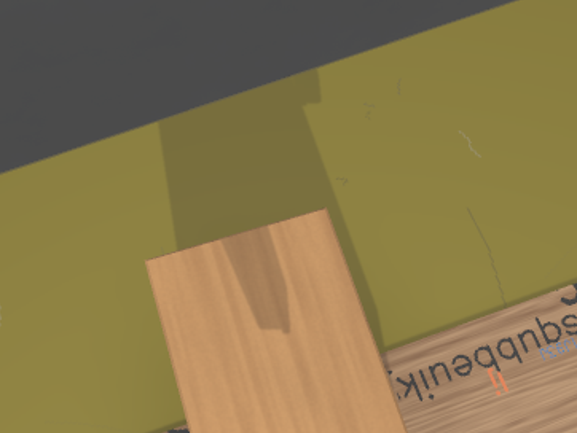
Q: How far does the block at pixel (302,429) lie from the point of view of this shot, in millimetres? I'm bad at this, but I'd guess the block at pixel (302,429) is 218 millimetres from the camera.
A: 154
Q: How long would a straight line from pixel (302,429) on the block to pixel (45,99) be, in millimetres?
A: 483
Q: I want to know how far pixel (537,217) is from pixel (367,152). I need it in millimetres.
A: 59
